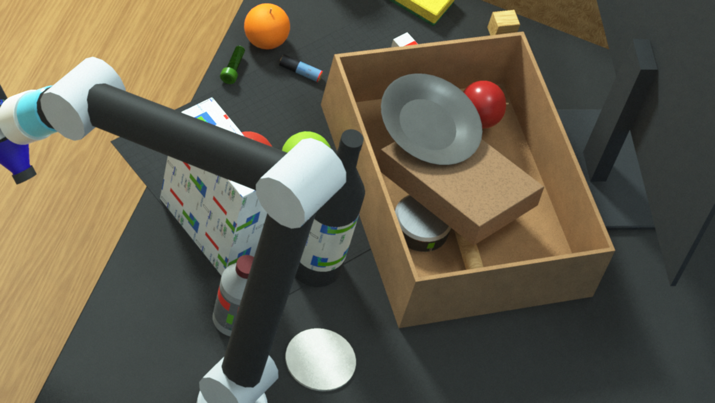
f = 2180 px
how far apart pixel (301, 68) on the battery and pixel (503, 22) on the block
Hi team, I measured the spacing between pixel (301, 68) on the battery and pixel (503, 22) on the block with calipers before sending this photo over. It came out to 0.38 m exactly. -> It's 0.38 m.
